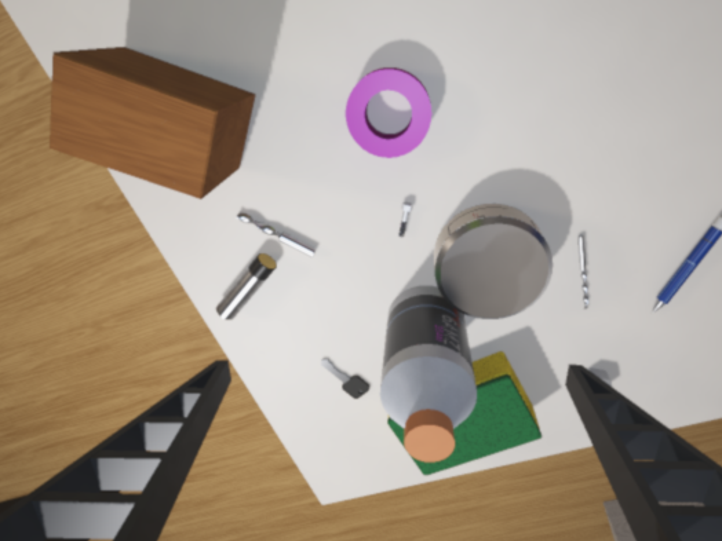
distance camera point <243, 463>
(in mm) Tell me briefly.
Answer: The range from the camera to point <243, 463> is 1422 mm.
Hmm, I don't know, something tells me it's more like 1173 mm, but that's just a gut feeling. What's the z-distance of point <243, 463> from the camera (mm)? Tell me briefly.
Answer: The depth of point <243, 463> is 1422 mm.
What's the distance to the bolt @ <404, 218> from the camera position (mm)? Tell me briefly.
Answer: Along the camera's viewing axis, the bolt @ <404, 218> is 363 mm out.
